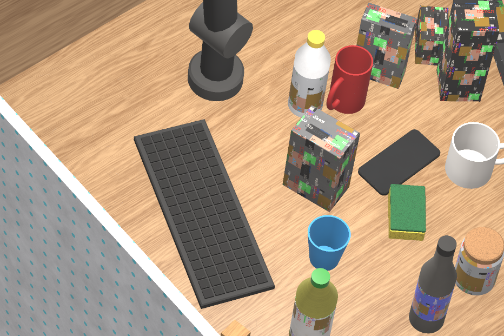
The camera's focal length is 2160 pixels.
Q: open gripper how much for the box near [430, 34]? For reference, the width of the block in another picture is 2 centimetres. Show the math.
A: Depth: about 388.9 cm
Opposite edges: (414, 32), (443, 38)
Apparent size = sqrt((443 - 414)^2 + (38 - 32)^2) = 30 px
Real size = depth * apparent size / focal length = 388.9 * 30 / 2160 = 5.4 cm
